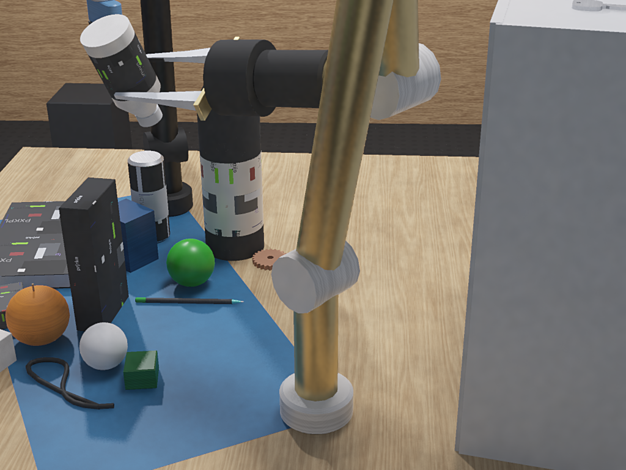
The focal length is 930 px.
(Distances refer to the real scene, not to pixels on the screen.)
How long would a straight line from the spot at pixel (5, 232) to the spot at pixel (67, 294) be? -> 19 cm
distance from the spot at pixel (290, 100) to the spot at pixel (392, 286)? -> 41.6 cm
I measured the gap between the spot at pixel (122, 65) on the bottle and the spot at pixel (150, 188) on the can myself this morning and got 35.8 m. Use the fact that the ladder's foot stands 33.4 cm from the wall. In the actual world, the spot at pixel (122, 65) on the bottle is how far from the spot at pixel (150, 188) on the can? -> It looks closer to 35.8 cm, so I'd double-check that 35.8 m.
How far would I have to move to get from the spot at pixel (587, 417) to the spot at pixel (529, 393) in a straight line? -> 6.2 cm
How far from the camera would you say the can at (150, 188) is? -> 137 cm
